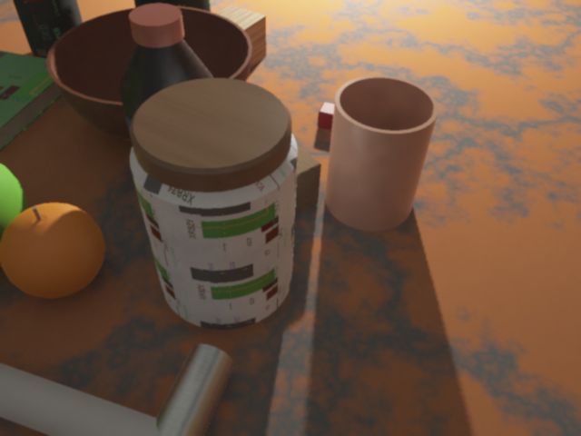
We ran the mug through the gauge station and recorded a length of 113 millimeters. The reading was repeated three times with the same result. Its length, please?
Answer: You said it's 113 millimeters.
